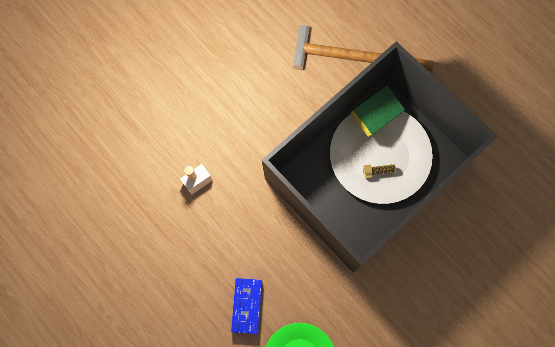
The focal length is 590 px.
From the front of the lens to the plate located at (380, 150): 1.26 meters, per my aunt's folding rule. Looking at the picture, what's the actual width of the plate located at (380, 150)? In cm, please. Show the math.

Distance from the camera = 126.0 cm (from the question)
Endpoints: (331, 160), (432, 155)
Apparent span = √((432 - 331)² + (160 - 155)²) = 101 px
True span = distance from the camera · apparent span / focal length = 126.0 · 101 / 590 = 21.6 cm
